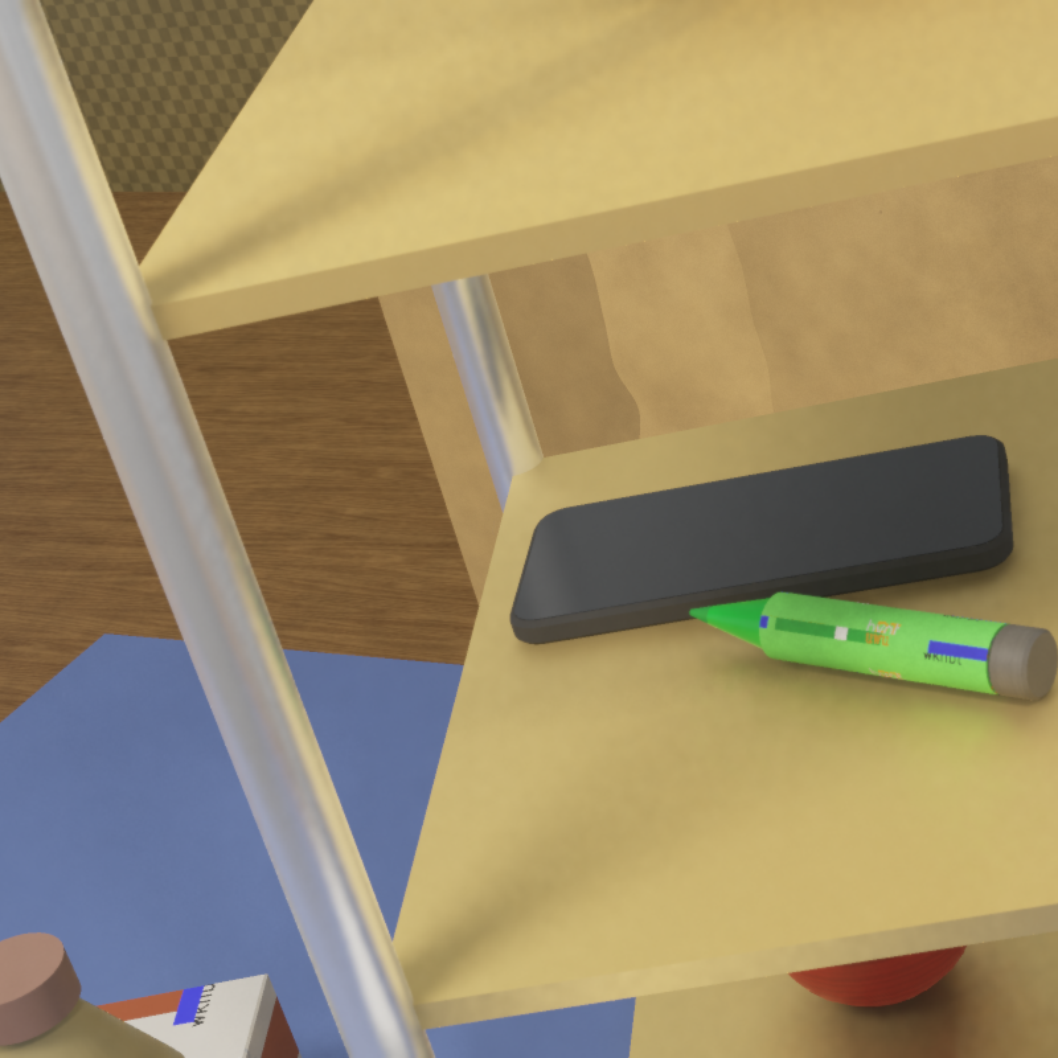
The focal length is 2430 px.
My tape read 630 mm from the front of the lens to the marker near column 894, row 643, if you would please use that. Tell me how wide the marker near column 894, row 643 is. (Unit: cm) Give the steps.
Depth = 63.0 cm (as stated)
Endpoints: (868, 674), (878, 605)
Size in the image = sqrt((878 - 868)^2 + (674 - 605)^2) = 70 px
True size = depth * size in the image / focal length = 63.0 * 70 / 2430 = 1.8 cm
